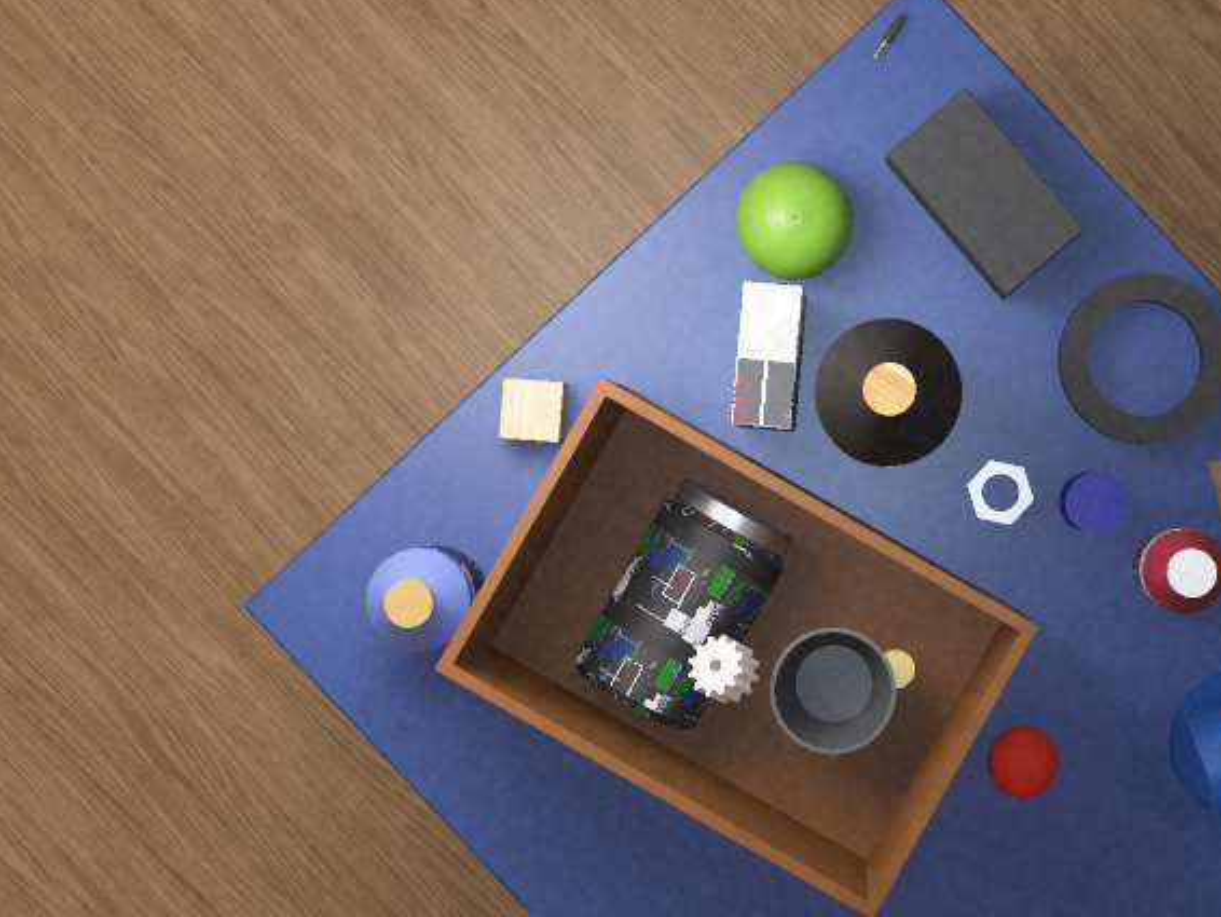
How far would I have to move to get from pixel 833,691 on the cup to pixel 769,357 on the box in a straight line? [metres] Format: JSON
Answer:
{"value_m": 0.27}
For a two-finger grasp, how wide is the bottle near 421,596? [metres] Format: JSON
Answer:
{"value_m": 0.06}
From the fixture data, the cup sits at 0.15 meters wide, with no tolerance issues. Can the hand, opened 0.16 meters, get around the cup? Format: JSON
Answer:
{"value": true}
